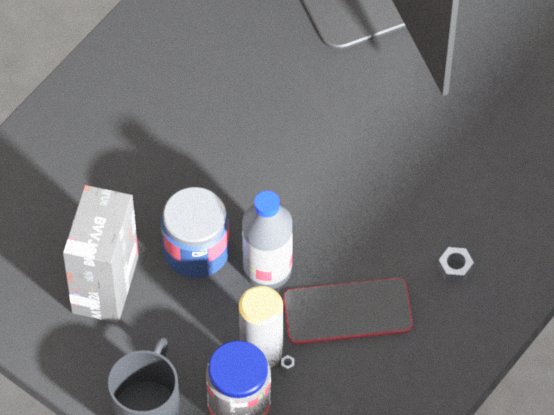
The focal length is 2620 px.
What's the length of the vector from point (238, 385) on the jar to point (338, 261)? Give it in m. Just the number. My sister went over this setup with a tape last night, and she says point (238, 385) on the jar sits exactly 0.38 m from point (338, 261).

0.38

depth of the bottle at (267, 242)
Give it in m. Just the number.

4.45

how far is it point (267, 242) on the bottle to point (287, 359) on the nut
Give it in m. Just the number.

0.22

